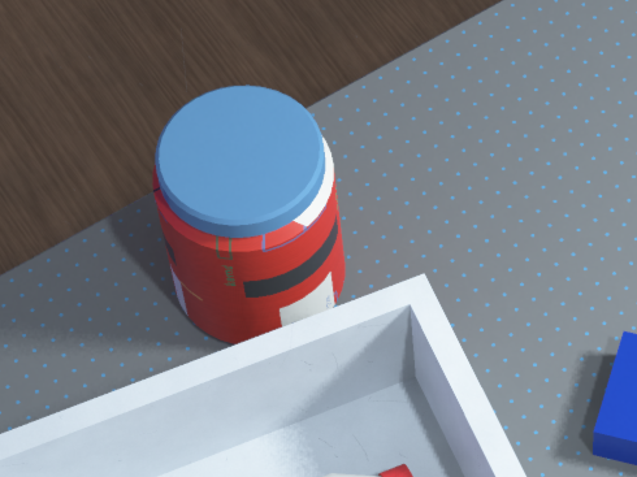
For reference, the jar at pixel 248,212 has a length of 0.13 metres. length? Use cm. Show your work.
True span ≈ 13.0 cm (given)
Answer: 13.0 cm
